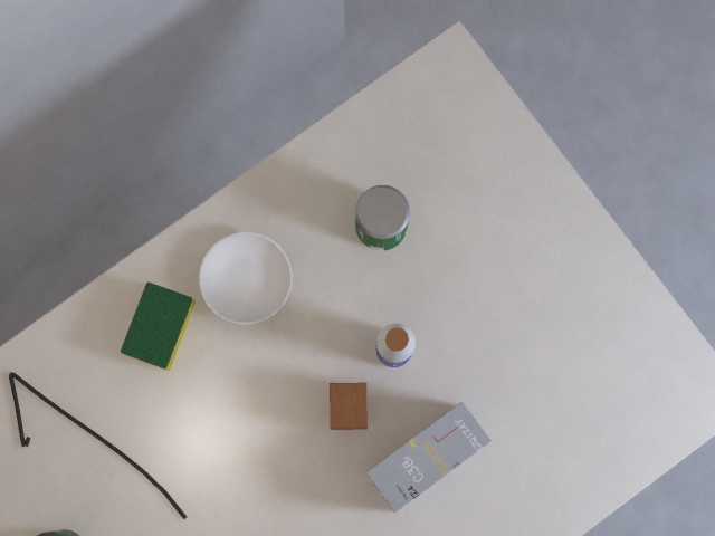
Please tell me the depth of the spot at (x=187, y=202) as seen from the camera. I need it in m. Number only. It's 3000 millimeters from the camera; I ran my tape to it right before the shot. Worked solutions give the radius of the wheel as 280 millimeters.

3

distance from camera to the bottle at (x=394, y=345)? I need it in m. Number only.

1.88

